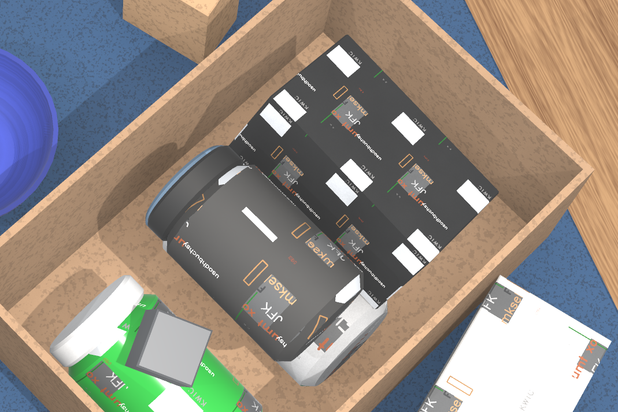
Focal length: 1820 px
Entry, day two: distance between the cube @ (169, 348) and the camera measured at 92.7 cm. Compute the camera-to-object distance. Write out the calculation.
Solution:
Depth = 92.7 cm (your figure)
Answer: 92.7 cm
